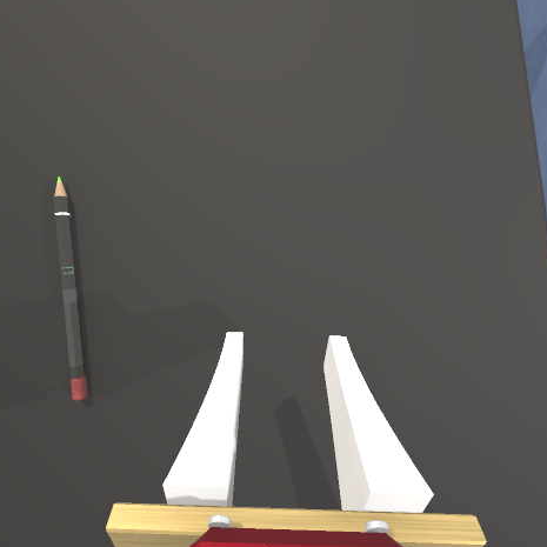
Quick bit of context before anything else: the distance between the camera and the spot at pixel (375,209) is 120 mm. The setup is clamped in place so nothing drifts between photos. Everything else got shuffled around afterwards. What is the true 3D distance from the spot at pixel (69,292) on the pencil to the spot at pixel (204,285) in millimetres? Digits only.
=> 56
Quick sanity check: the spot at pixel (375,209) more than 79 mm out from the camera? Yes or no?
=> yes
